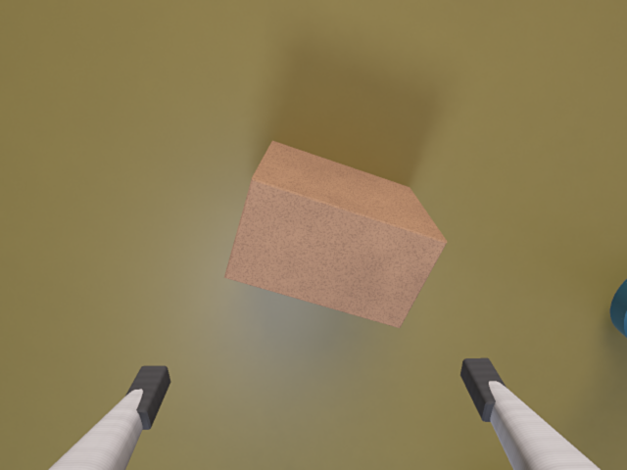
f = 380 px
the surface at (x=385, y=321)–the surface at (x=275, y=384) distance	20 centimeters.
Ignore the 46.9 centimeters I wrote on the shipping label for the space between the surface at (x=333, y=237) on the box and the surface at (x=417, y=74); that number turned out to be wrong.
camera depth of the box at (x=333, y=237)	20.4 centimeters.
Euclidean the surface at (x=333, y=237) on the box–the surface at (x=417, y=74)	13.6 centimeters.
